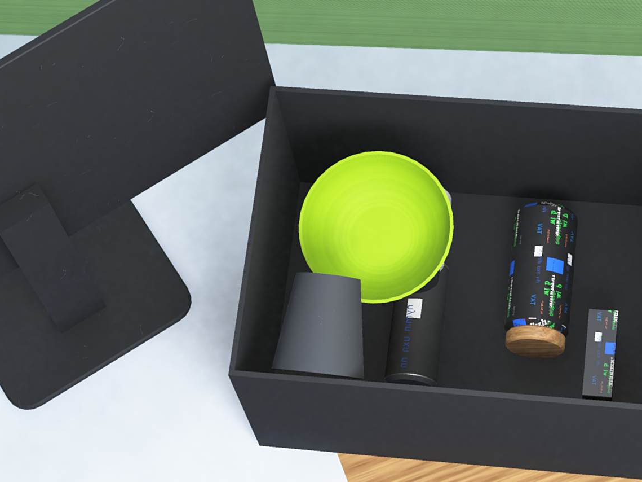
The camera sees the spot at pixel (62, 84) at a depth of 189 cm.
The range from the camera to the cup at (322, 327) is 197 cm.
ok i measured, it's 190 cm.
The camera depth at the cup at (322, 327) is 190 cm.
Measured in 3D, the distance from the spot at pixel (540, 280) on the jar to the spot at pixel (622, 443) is 20 cm.
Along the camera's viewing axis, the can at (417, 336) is 207 cm out.
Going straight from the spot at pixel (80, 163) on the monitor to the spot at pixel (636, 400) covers 59 cm.
